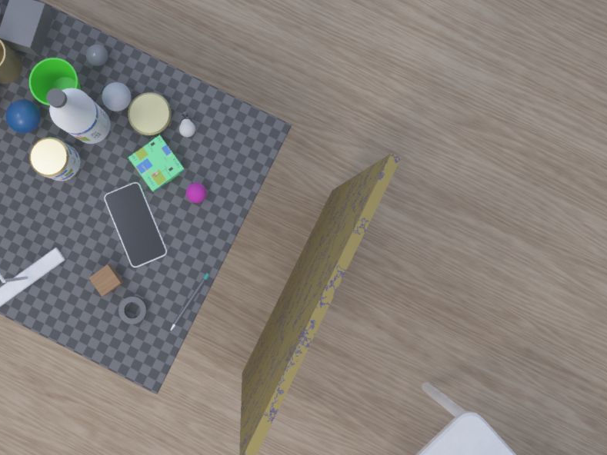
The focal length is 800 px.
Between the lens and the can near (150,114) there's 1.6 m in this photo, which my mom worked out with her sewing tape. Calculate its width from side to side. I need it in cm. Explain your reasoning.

Depth ~ 160.0 cm (your figure)
Edges: (134, 99), (165, 130)
Span in pixels = sqrt((165 - 134)**2 + (130 - 99)**2) = 44 px
True span = depth * span in pixels / focal length = 160.0 * 44 / 800 = 8.8 cm
